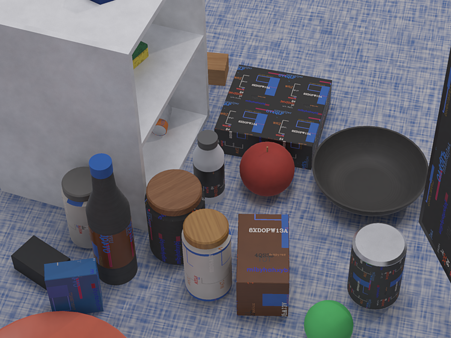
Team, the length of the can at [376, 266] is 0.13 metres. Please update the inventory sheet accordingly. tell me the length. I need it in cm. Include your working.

True span ≈ 13.0 cm (given)
So the length is 13.0 cm.
